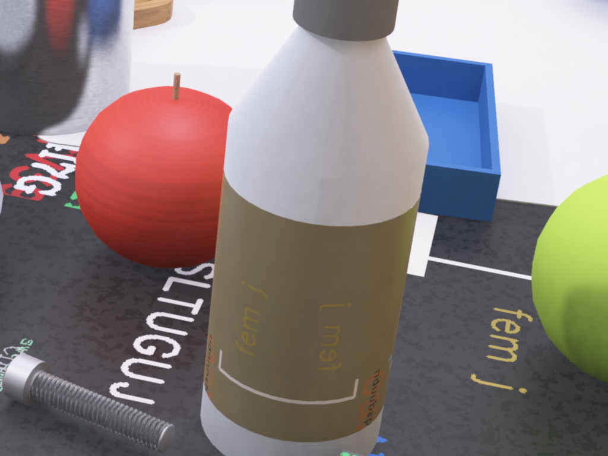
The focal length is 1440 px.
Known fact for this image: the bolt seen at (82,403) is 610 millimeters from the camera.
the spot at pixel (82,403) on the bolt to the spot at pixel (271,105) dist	161 millimeters.
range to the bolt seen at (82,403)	610 millimeters.
